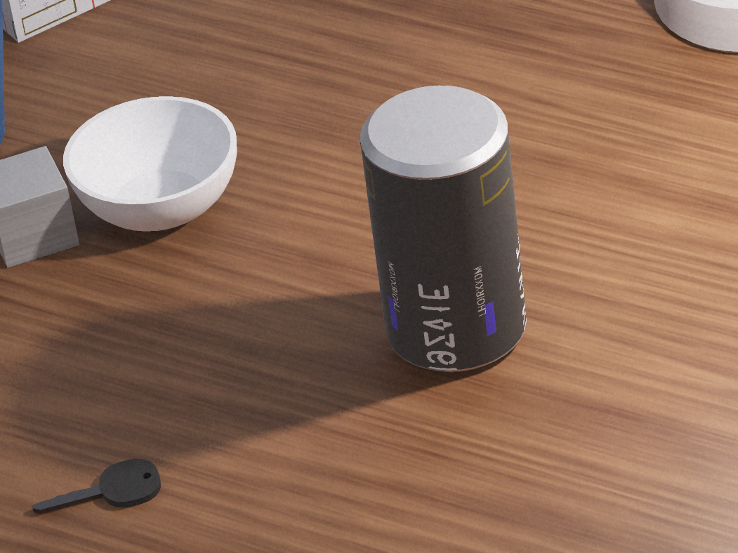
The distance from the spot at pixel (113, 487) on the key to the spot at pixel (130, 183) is 0.2 m.
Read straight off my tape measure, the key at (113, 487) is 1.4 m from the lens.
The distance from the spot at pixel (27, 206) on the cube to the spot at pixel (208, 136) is 0.1 m.
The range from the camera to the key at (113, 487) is 1.4 m.
